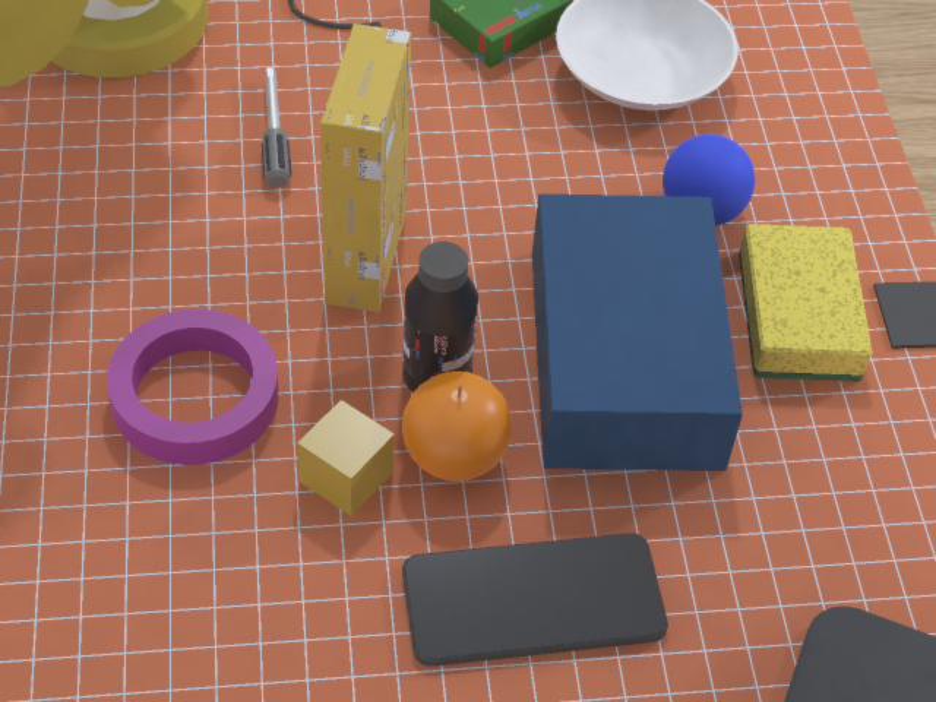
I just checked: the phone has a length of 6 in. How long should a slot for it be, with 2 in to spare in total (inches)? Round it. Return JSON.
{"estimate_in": 8}

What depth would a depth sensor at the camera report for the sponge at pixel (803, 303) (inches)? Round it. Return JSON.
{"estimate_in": 45}

